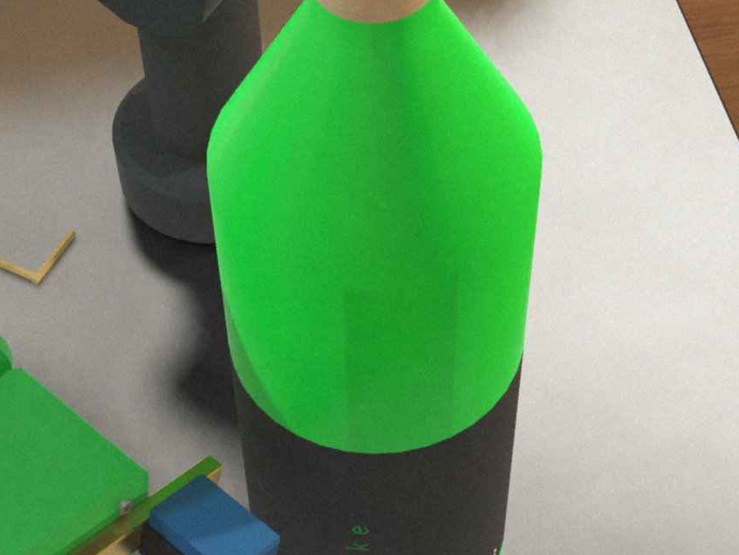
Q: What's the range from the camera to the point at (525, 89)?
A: 79 centimeters
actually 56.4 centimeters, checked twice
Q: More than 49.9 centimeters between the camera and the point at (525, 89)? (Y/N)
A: Y
